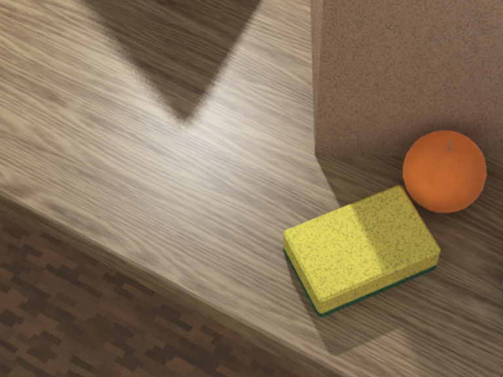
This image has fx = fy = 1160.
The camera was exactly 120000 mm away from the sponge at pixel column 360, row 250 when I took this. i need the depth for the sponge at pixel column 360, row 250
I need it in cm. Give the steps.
120000 mm can't be right, so I'll go by the picture.
True size ≈ 10.0 cm
Endpoints: (297, 276), (423, 222)
Size in pixels = √((423 − 297)² + (276 − 222)²) = 137 px
Depth = focal length × true size / size in pixels = 1160 × 10.0 / 137 = 84.7 cm
